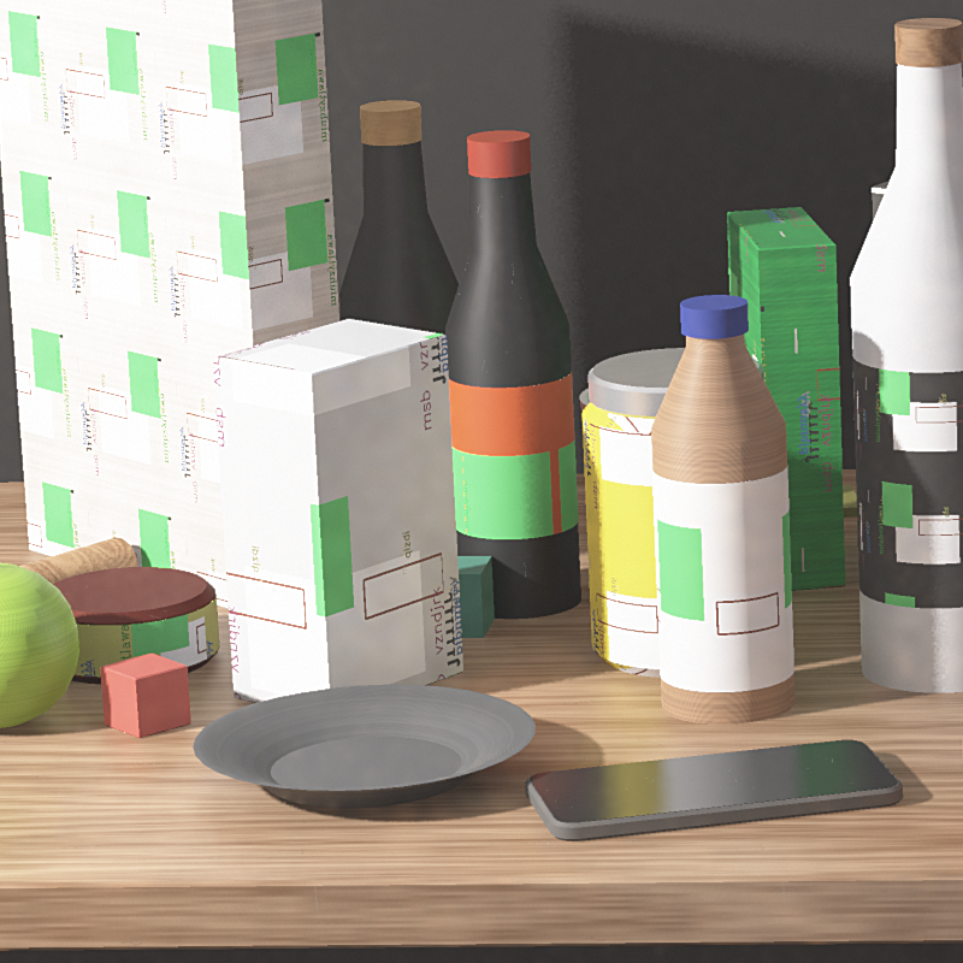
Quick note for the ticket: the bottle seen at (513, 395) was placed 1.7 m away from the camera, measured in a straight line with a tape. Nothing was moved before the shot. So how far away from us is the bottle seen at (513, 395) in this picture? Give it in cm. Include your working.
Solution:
Distance ≈ 170.0 cm (from the question)
No estimate is needed, so the answer is 170.0 cm.
